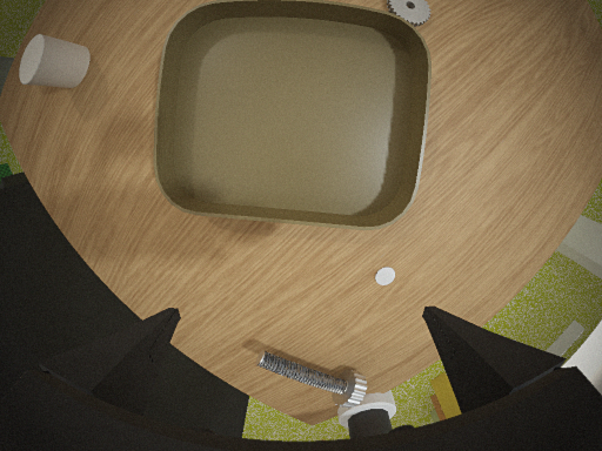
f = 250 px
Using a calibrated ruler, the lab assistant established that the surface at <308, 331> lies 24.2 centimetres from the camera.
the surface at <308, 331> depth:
24.2 centimetres
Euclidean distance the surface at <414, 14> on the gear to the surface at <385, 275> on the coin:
23.2 centimetres
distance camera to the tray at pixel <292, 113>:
17.3 centimetres
